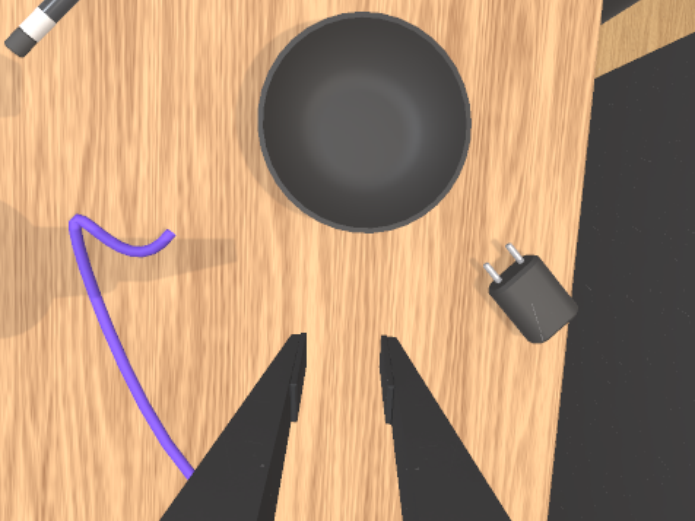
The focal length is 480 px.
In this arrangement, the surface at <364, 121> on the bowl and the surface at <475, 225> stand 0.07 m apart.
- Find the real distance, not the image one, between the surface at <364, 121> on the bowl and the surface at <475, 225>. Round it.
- 0.07 m
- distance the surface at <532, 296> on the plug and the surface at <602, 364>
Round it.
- 0.48 m
